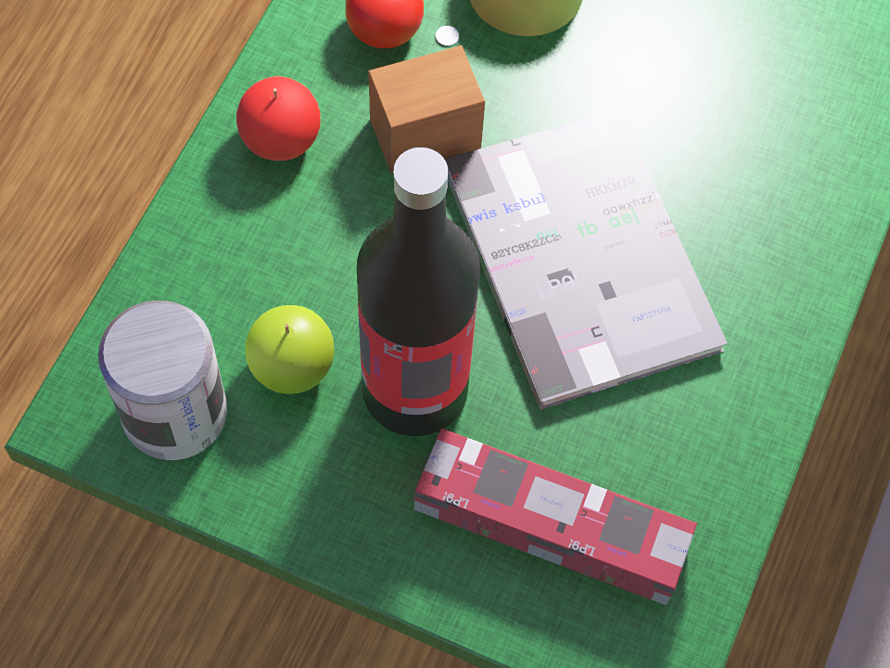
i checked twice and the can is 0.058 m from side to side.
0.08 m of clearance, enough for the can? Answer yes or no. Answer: yes
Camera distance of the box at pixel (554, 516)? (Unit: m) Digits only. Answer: 0.899
